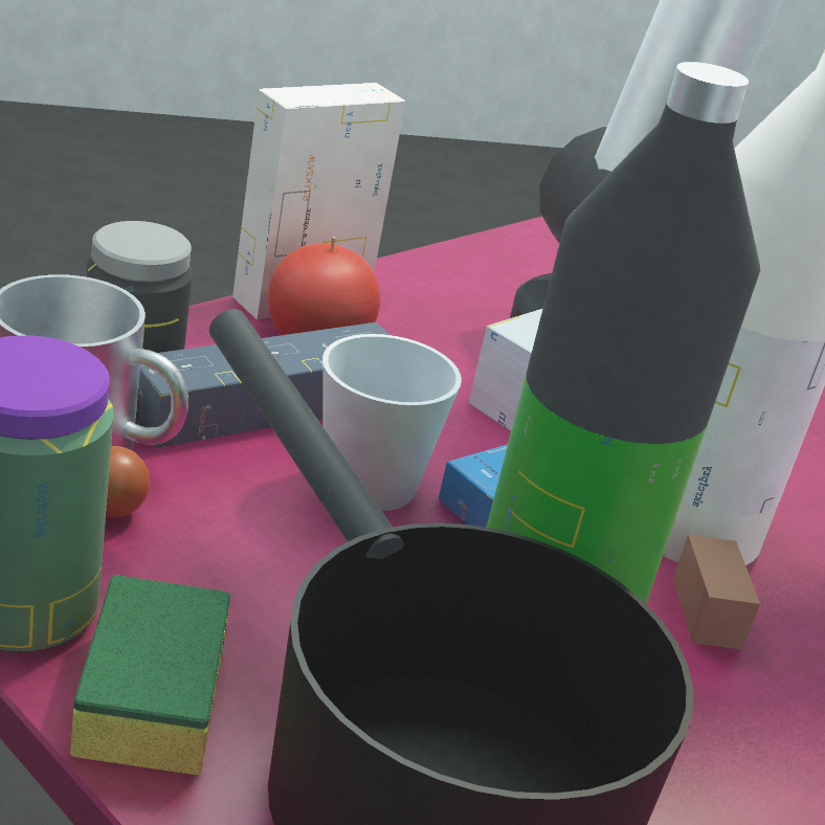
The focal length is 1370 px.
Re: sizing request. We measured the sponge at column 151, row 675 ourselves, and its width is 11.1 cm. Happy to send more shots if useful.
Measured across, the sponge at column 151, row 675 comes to 11.1 cm.
